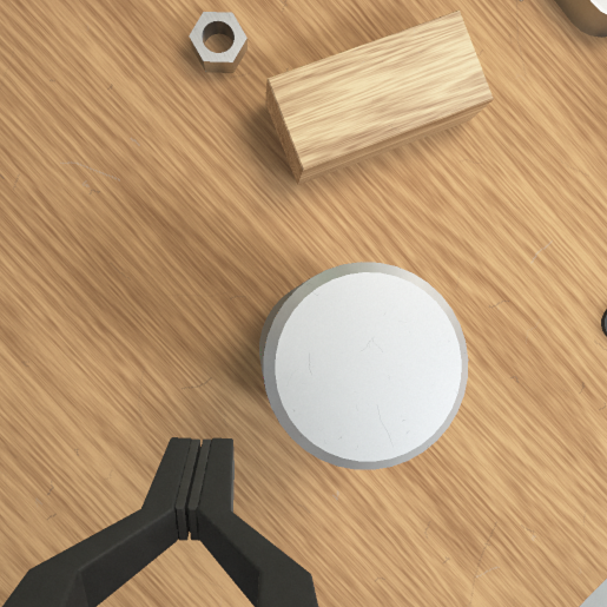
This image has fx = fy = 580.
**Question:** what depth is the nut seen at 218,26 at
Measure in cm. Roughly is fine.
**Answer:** That's 30 cm.

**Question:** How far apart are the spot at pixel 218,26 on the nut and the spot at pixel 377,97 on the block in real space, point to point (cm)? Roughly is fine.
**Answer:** approx 9 cm

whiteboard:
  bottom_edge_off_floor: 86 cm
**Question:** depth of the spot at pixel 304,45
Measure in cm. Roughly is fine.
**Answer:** The spot at pixel 304,45 sits about 31 cm away.

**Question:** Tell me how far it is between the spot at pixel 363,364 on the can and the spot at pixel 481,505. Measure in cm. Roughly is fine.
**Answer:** ~16 cm

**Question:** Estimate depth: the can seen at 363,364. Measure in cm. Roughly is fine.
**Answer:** It's about 20 cm away.

